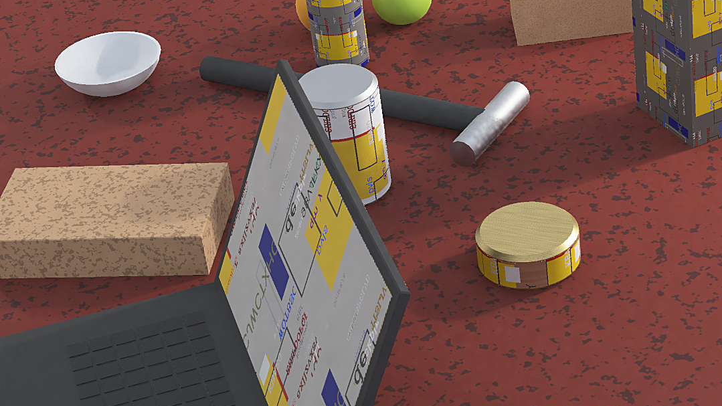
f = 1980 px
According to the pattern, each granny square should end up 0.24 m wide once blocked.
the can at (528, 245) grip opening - 0.08 m.
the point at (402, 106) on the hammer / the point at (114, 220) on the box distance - 0.3 m.
